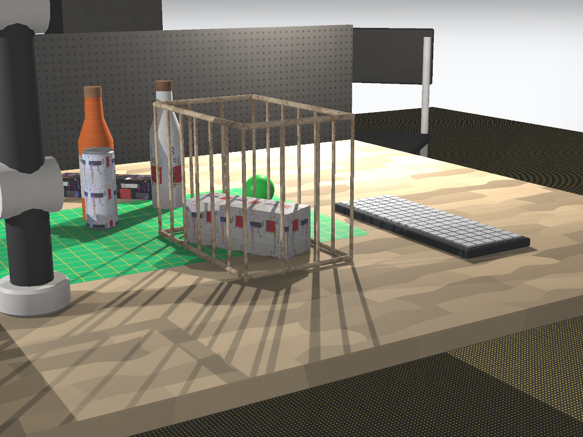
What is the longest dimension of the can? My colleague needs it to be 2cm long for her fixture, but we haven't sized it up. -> approximately 14cm
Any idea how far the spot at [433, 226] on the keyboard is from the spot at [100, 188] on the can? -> approximately 55cm
